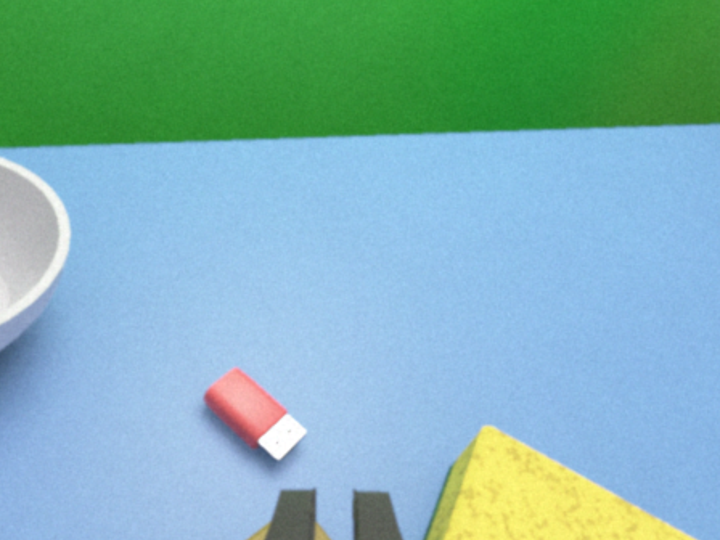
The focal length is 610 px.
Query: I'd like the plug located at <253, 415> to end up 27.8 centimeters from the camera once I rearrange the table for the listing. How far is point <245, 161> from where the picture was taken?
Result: 30.8 centimeters
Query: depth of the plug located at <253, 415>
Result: 20.1 centimeters
